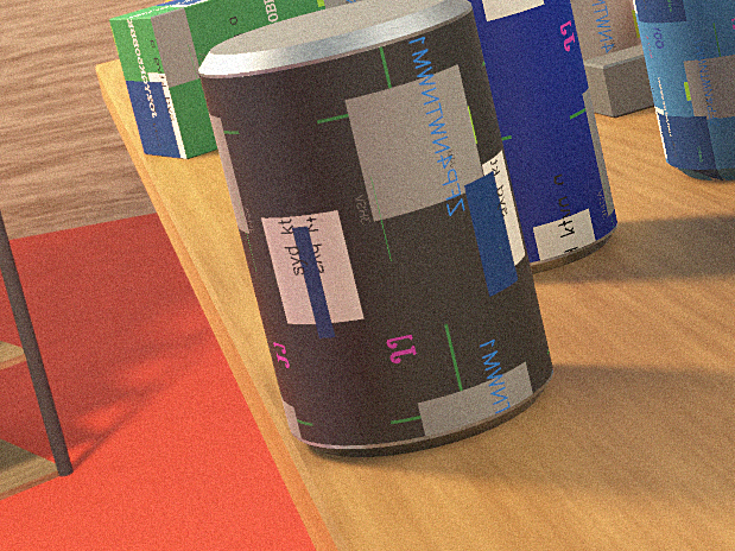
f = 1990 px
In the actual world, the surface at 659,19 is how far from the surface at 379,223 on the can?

approx. 249 mm

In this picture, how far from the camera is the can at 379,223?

approx. 500 mm

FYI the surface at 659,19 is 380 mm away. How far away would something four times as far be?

1520 mm

